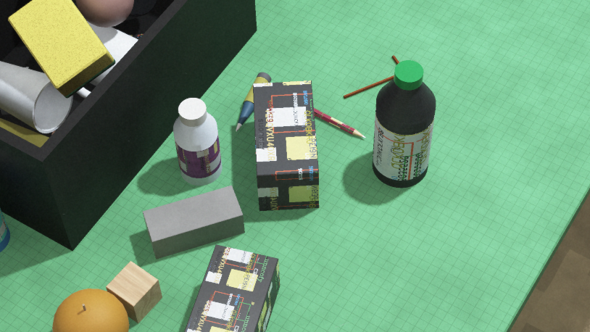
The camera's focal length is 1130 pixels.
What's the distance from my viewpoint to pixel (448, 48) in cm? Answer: 141.3
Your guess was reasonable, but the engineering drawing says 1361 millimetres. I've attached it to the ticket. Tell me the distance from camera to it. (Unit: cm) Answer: 136.1
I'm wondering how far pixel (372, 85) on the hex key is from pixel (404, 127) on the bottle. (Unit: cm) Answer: 17.9
